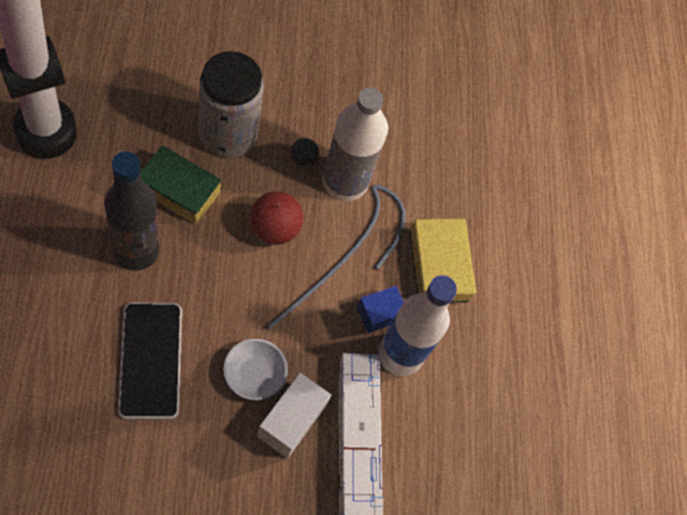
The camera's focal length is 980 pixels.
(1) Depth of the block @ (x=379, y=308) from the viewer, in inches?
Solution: 49.3 in
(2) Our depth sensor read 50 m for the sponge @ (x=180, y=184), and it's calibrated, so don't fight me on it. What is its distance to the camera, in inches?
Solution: I think there's been a mix-up: it looks like 50.4 in, not 50 m.
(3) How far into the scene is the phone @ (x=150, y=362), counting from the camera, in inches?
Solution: 47.6 in
